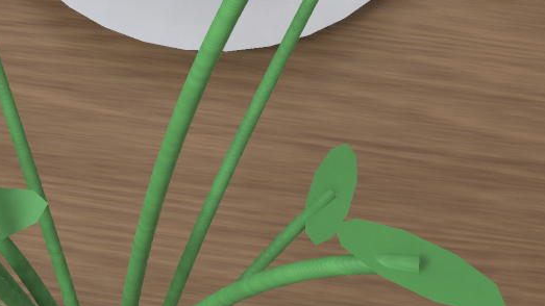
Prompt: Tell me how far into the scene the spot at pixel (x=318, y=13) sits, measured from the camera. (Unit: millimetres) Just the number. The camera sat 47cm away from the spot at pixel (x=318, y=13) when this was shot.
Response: 470

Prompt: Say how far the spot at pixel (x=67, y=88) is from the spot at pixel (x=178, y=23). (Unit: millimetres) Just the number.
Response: 41

